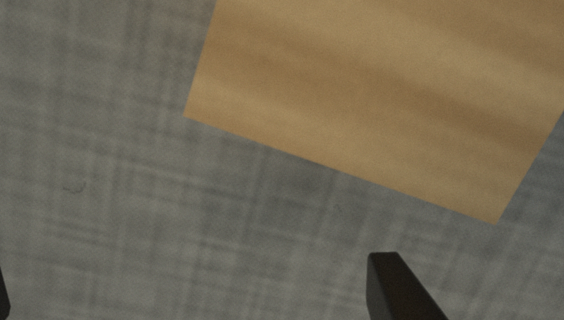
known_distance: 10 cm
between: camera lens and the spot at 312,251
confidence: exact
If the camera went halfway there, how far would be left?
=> 5 cm
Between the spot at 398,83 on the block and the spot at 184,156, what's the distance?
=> 5.4 cm
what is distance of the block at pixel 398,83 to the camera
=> 4.9 cm
